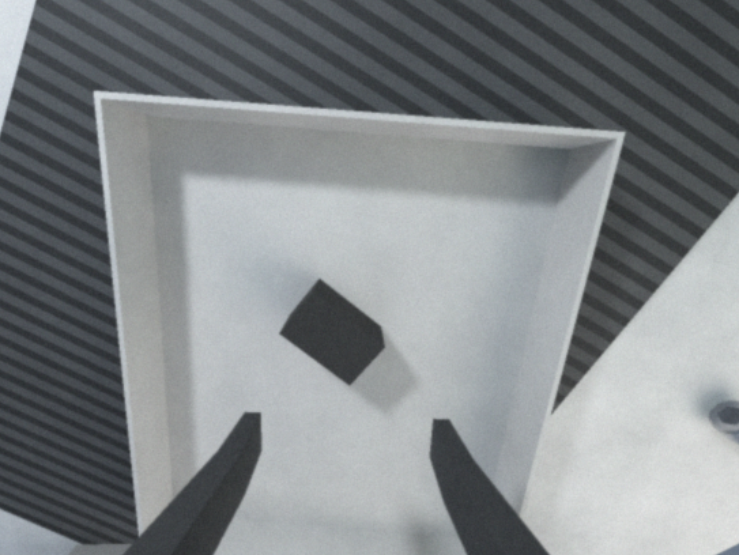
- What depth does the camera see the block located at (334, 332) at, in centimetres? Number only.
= 19.5
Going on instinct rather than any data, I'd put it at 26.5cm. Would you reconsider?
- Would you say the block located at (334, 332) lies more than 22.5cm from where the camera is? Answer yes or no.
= no
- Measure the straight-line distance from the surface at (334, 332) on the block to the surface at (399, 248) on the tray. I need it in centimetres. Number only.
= 6.6
